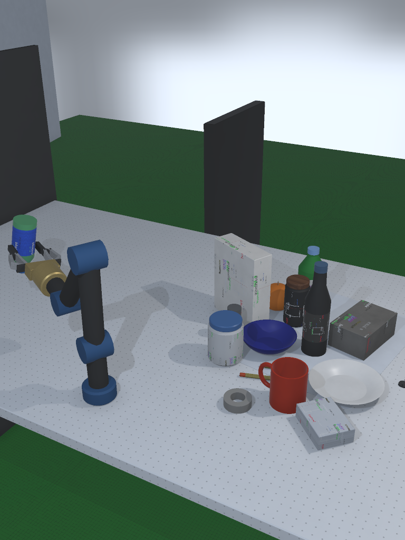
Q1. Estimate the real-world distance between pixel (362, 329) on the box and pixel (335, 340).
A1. Looks like 0.07 m.

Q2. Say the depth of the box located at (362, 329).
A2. Maybe 1.45 m.

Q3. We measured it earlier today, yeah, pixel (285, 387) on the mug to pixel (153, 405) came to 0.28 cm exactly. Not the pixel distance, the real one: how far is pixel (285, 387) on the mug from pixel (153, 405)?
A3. Roughly 0.28 m. The 0.28 cm figure must have the wrong number or unit.

